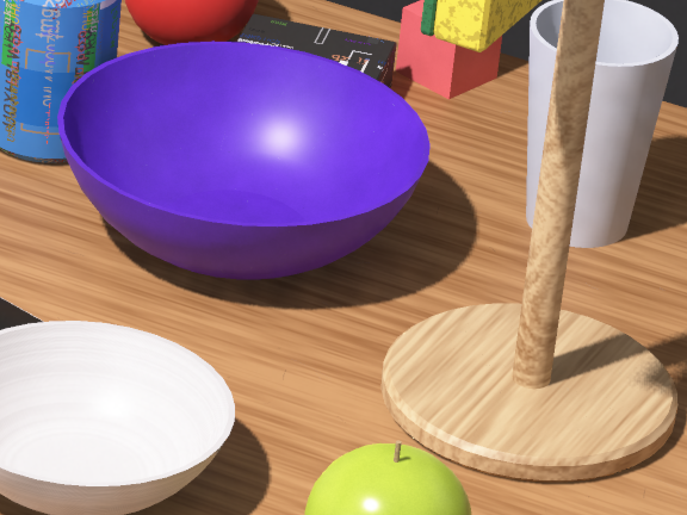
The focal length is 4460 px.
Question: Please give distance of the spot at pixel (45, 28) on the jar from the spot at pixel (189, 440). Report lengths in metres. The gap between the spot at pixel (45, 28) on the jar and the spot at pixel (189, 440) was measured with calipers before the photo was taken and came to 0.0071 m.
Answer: That 0.0071 m doesn't fit this picture. I'd estimate 0.29 m.

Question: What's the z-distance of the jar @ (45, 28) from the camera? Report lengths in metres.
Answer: Approx. 2.27 m

